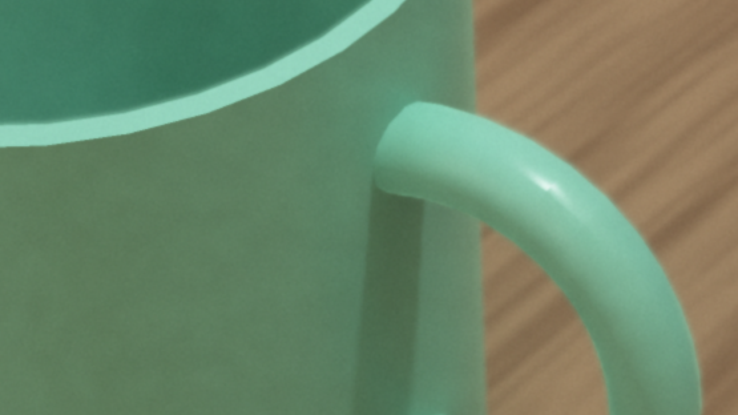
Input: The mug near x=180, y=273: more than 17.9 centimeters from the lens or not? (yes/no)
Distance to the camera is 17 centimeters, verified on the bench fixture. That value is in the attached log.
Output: no
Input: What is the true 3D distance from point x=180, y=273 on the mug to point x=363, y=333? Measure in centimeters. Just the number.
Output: 2.8
